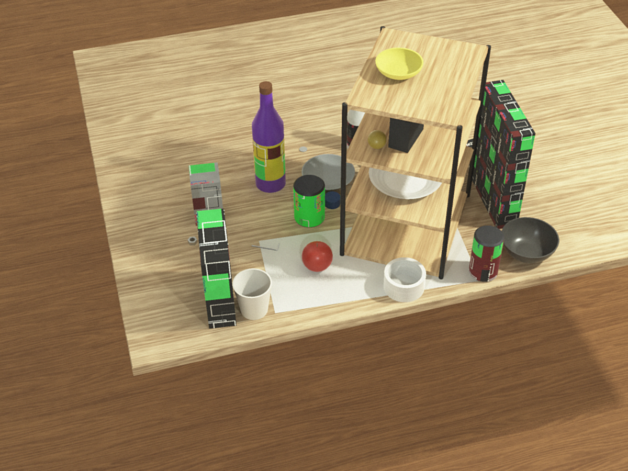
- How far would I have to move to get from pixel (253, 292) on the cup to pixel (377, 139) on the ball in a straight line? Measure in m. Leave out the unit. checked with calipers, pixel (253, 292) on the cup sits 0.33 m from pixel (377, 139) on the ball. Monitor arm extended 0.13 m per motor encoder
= 0.33
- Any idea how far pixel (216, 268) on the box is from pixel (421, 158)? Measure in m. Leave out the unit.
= 0.37
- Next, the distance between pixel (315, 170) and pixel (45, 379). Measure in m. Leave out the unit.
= 0.97
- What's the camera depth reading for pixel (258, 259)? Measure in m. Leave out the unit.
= 1.73
